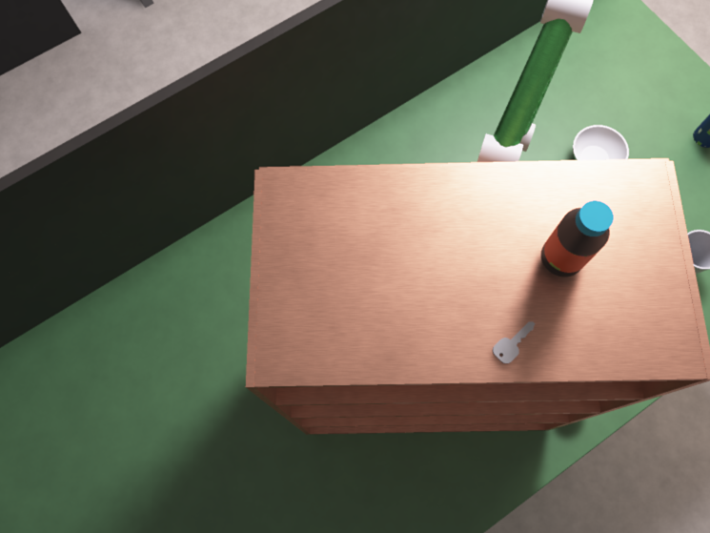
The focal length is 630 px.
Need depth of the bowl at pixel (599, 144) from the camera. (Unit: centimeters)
139.2 centimetres
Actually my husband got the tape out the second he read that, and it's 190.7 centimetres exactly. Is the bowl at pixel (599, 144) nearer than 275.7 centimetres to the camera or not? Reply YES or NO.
YES
